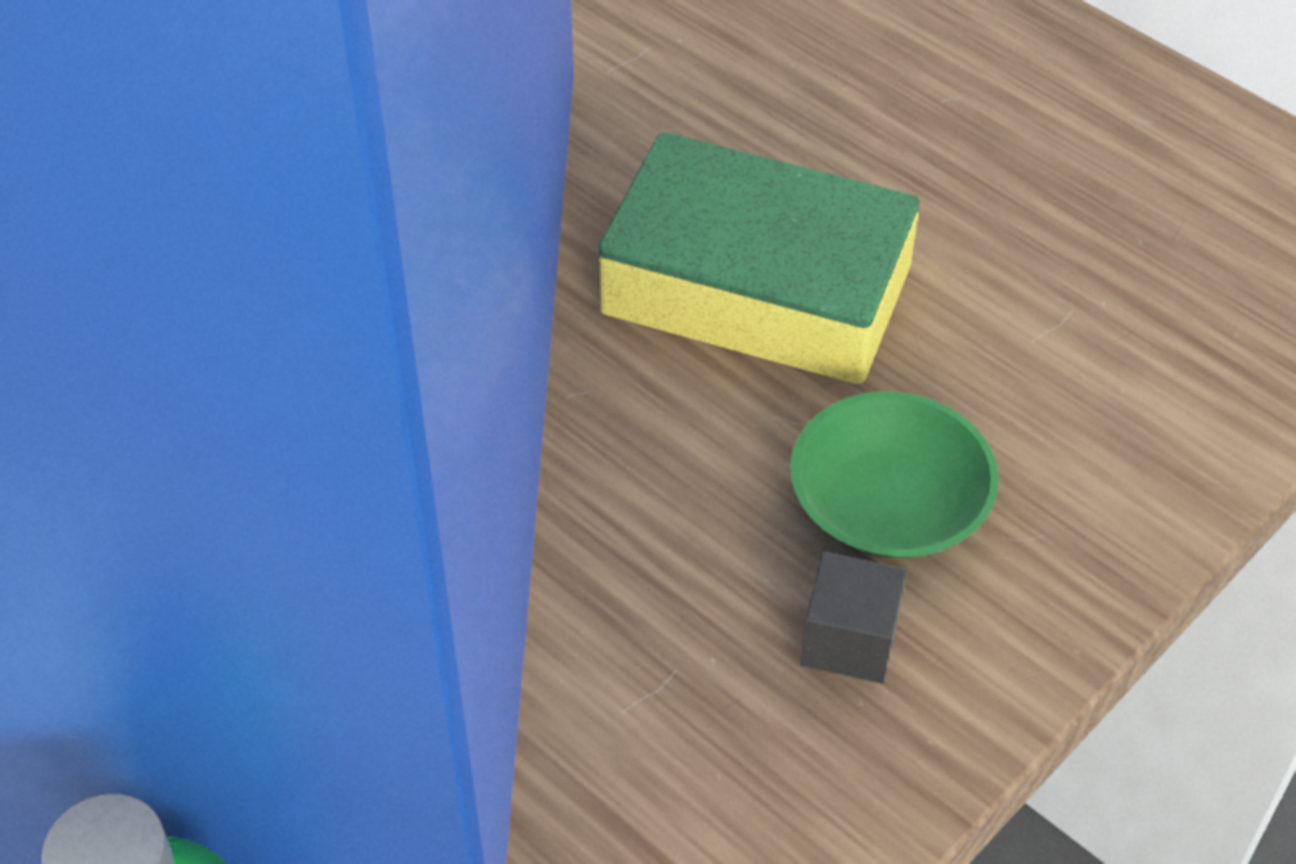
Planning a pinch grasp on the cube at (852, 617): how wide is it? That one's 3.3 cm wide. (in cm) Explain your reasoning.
Physical span = 3.3 cm (your figure)
There's nothing to calculate: the width is 3.3 cm.
